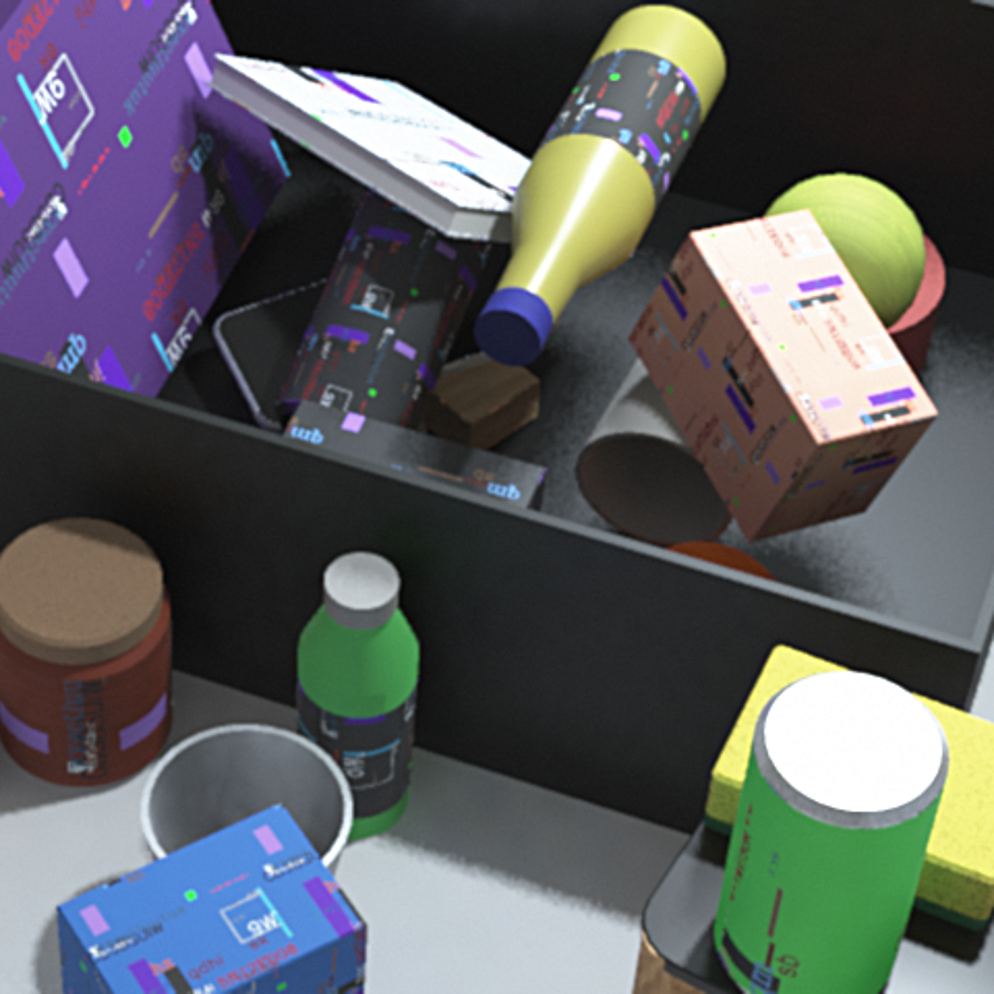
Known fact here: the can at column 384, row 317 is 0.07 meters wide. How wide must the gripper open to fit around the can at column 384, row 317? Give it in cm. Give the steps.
Real span ≈ 7.0 cm (given)
No estimate is needed, so the answer is 7.0 cm.
